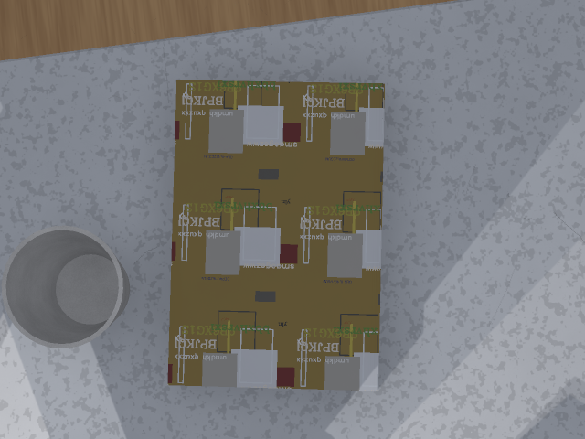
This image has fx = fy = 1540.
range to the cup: 1116 millimeters.
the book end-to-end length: 215 millimeters.
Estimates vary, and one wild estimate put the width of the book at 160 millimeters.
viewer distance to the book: 1088 millimeters.
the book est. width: 148 millimeters.
